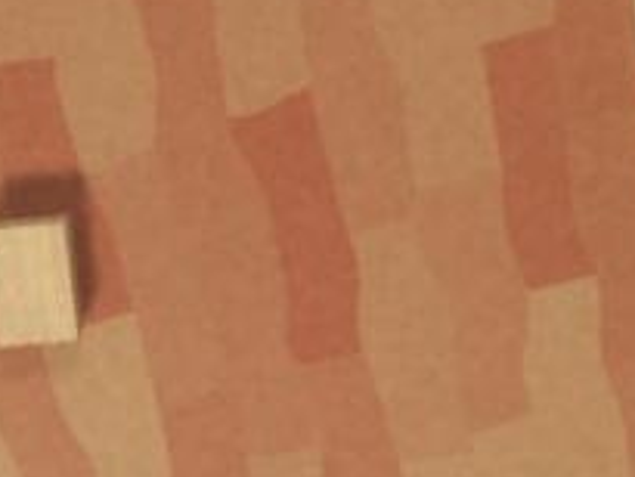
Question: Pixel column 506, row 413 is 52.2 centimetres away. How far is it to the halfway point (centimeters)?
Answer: That comes to 26.1 centimetres.

